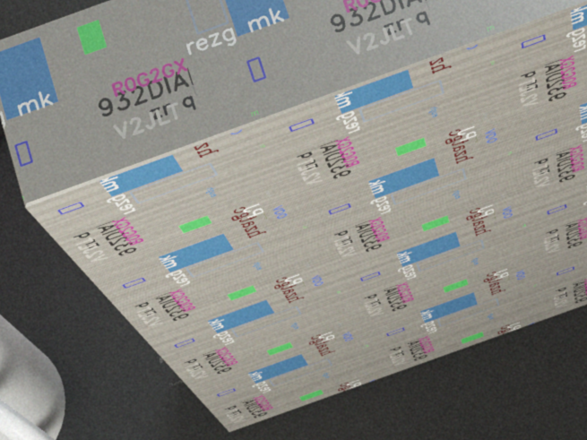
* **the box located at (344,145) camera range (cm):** 57.5
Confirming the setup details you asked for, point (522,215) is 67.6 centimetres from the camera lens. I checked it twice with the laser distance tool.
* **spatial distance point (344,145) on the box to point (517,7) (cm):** 7.1
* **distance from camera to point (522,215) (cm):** 67.6
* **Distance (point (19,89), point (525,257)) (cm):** 23.8
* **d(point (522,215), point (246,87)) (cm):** 16.5
